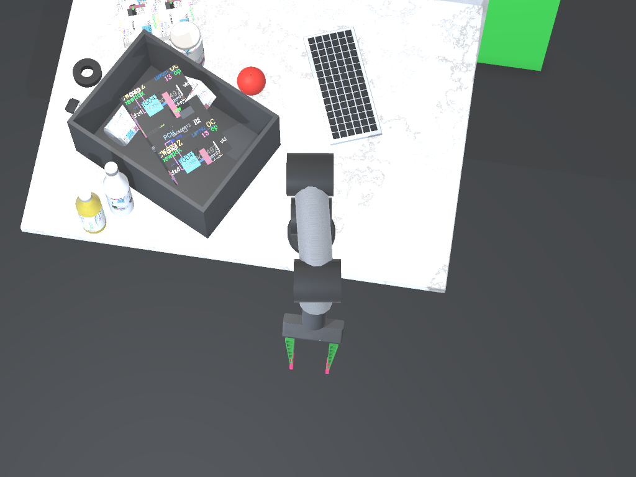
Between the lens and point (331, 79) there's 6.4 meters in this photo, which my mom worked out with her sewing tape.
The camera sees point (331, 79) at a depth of 6.4 meters.
